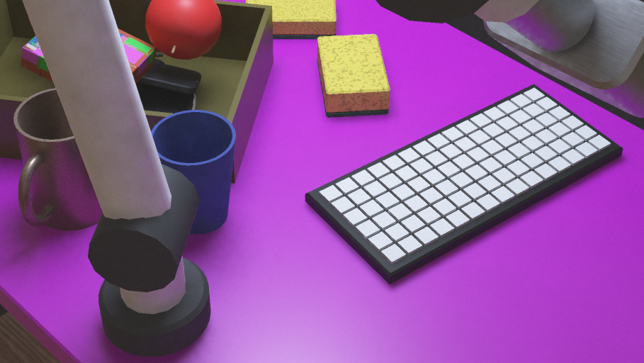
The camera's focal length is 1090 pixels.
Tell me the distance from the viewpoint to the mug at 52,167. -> Approx. 965 mm.
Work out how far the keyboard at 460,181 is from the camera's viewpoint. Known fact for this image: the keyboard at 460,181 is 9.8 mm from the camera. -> I think there's been a mix-up: it looks like 1047 mm, not 9.8 mm.
